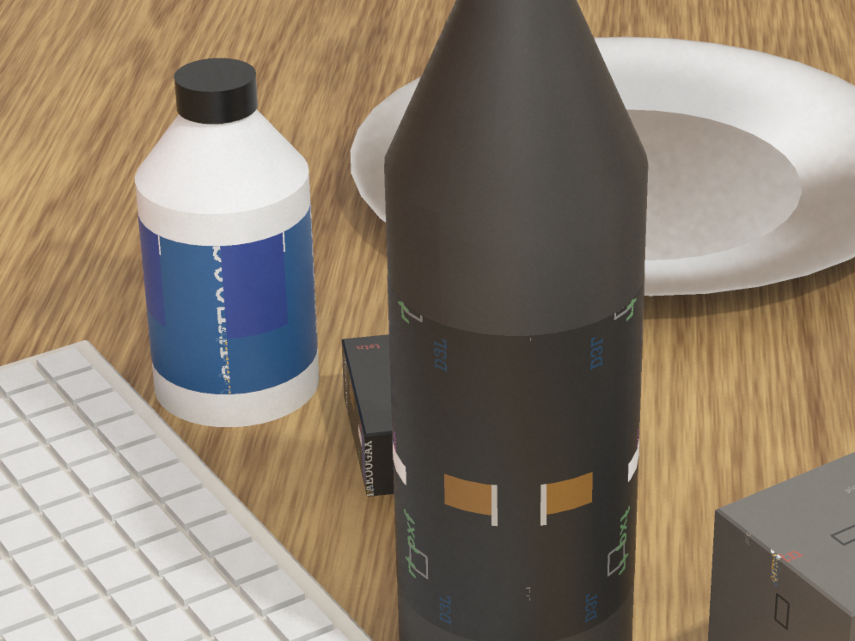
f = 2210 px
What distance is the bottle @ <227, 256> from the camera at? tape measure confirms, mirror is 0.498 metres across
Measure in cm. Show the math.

Actual span ≈ 14.1 cm
Edge pixels: (211, 59), (243, 425)
Span in the image = √((243 − 211)² + (425 − 59)²) = 367 px
Depth = focal length × actual span ÷ span in the image = 2210 × 14.1 ÷ 367 = 84.9 cm
